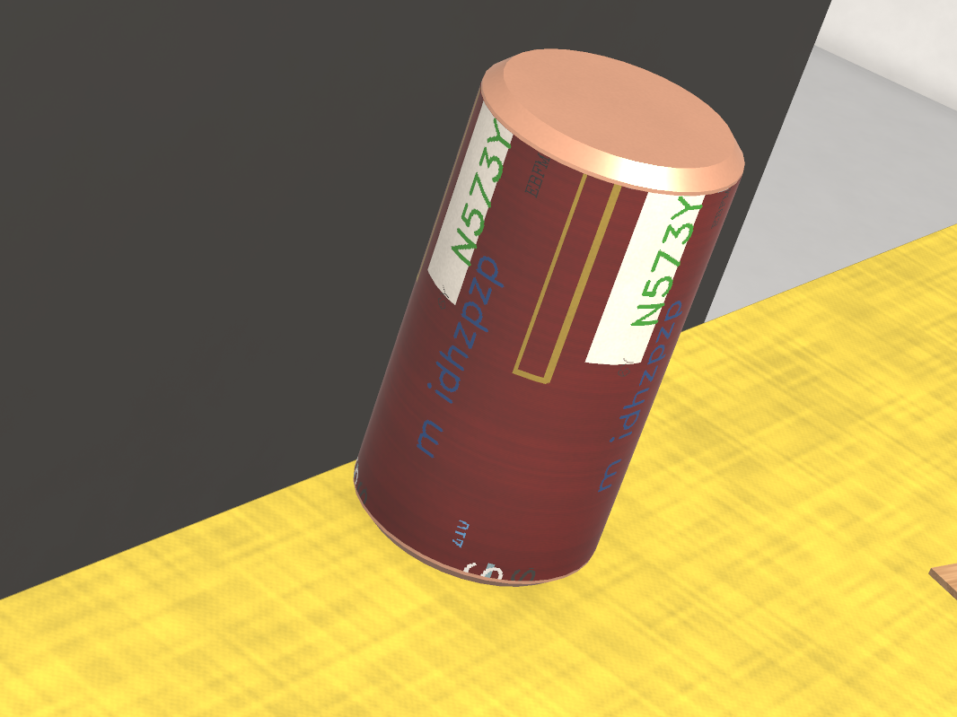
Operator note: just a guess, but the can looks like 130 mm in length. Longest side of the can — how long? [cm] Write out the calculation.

Distance from the camera ≈ 62.2 cm
Opposite edges: (461, 578), (632, 65)
Span in pixels = sqrt((632 - 461)^2 + (578 - 65)^2) = 541 px
Focal length ≈ 2520 px
Real span = distance from the camera * span in pixels / focal length = 62.2 * 541 / 2520 = 13.4 cm
